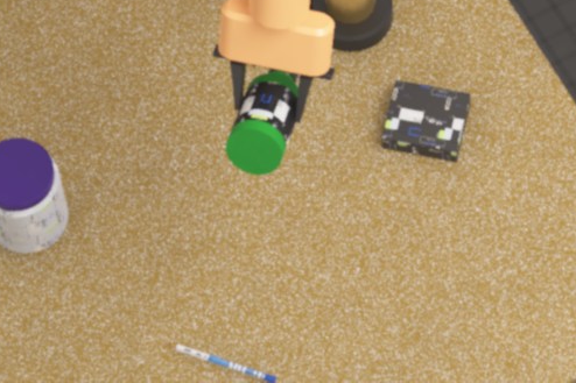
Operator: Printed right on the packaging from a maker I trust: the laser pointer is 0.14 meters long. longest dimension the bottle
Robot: About 0.1 meters
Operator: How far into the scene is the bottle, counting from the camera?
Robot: About 3.8 meters
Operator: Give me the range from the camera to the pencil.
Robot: About 4.1 meters
